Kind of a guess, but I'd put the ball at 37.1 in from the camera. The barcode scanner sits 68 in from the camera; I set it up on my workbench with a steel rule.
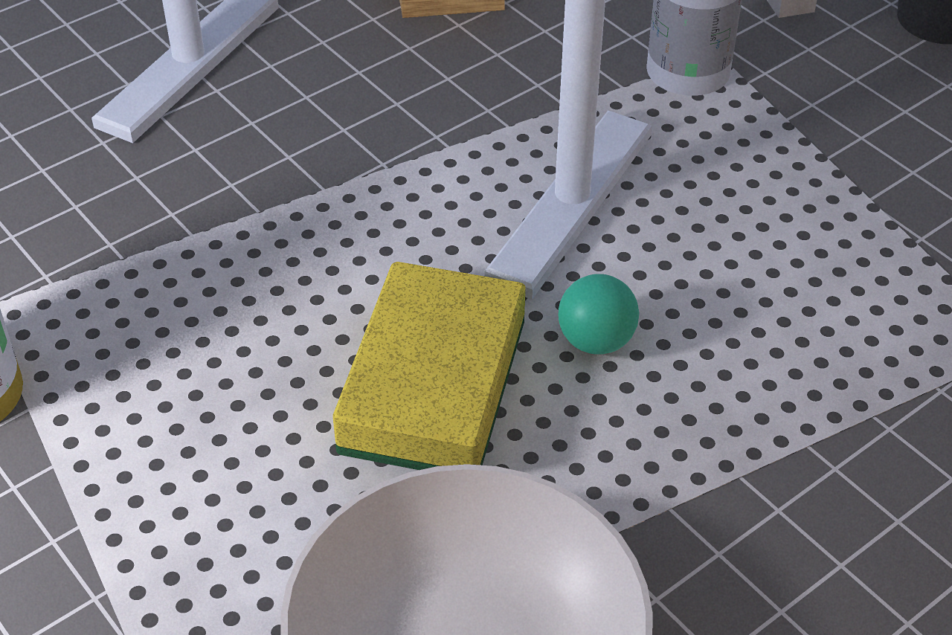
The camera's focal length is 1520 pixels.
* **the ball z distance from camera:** 30.9 in
